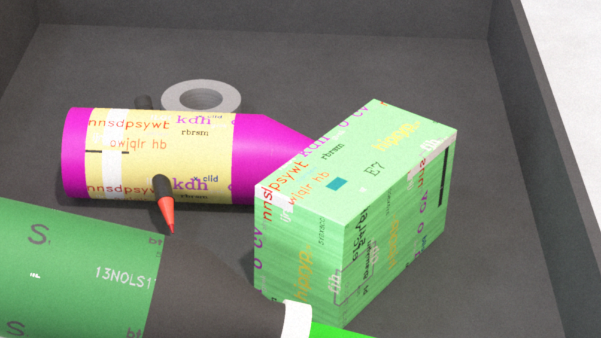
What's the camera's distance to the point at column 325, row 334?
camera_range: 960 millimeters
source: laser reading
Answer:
960 millimeters from the camera.
